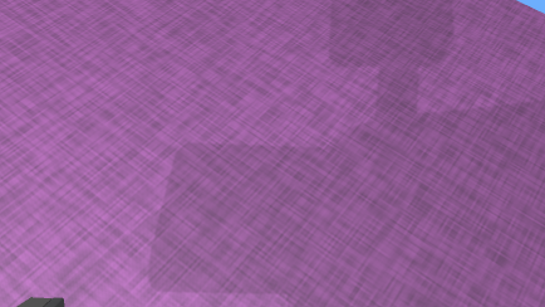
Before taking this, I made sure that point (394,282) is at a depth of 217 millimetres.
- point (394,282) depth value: 217 millimetres.
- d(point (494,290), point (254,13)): 221 millimetres.
